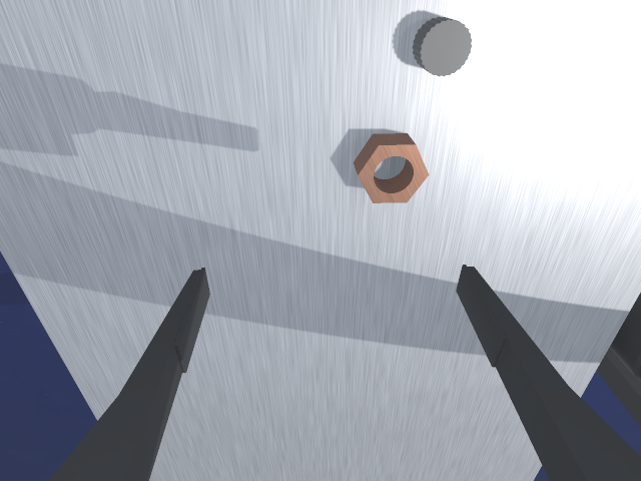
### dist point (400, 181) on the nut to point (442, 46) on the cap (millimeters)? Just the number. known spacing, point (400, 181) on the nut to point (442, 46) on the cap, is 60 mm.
60

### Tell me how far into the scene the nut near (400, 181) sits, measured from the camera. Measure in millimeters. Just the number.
190

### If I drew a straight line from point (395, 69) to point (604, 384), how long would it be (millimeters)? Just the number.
1425

